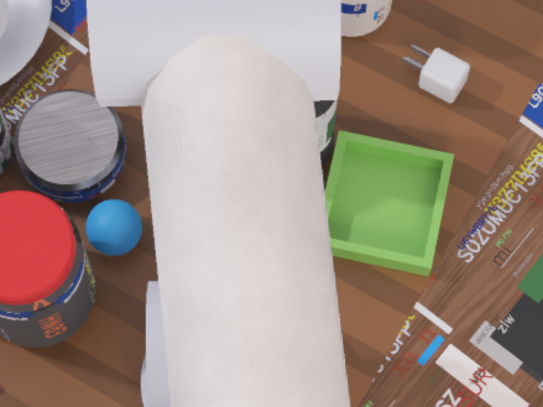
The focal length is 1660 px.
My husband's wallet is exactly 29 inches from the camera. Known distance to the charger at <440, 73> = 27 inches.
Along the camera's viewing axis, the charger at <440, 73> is 27 inches out.
